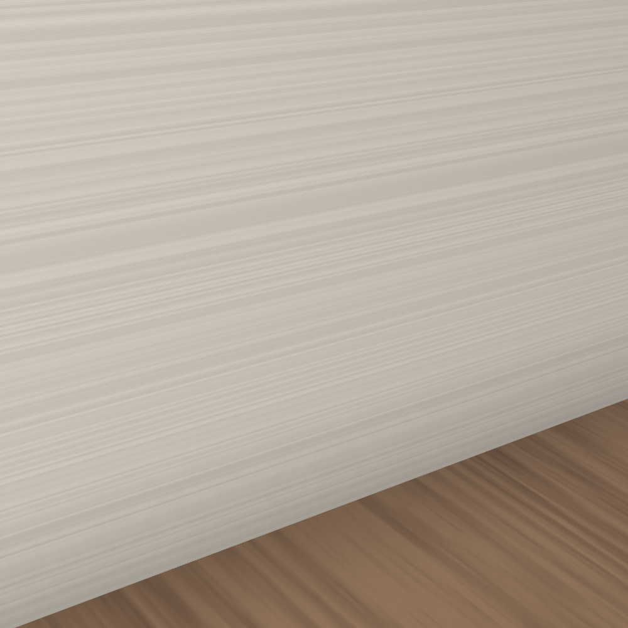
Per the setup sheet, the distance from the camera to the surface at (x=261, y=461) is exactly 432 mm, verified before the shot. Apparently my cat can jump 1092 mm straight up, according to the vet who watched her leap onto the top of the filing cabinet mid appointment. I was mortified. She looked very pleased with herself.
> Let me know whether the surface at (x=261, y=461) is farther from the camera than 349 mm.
yes
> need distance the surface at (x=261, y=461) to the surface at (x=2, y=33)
It comes to 173 mm.
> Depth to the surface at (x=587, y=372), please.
It's 535 mm away.
